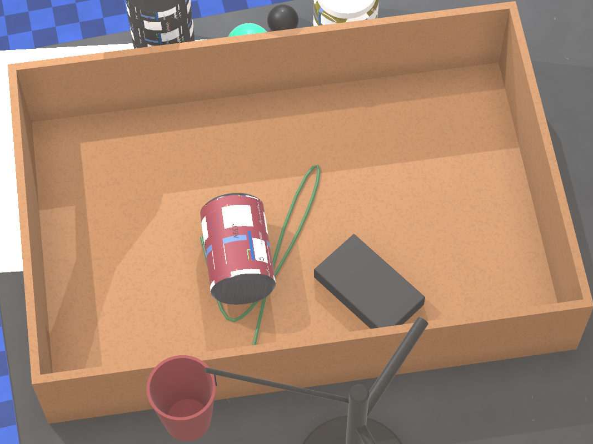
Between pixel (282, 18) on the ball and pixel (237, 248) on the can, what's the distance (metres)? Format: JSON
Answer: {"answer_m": 0.35}
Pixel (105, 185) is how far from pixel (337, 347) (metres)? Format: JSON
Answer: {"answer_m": 0.39}
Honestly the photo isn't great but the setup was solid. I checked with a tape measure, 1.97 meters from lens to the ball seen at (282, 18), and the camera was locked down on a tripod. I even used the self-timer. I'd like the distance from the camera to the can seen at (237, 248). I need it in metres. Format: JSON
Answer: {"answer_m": 1.78}
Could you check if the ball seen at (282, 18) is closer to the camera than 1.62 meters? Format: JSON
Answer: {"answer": false}
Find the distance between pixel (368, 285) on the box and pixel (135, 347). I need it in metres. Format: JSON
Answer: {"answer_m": 0.28}
